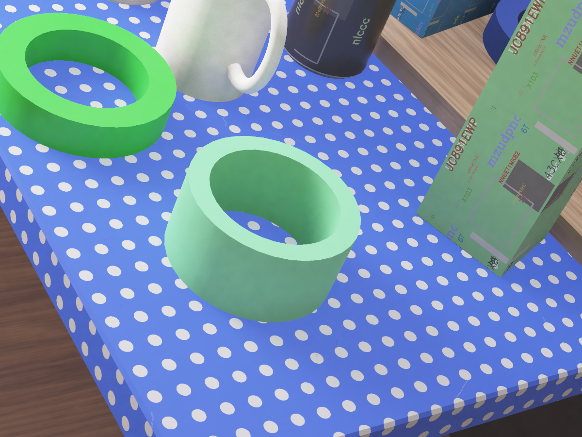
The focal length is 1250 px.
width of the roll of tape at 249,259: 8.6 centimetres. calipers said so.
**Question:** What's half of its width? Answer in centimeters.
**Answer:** That would be 4.3 centimetres.

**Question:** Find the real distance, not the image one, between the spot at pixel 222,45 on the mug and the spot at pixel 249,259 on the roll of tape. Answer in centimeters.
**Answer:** 16.8 centimetres

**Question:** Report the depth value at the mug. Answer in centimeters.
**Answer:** The depth is 69.7 centimetres.

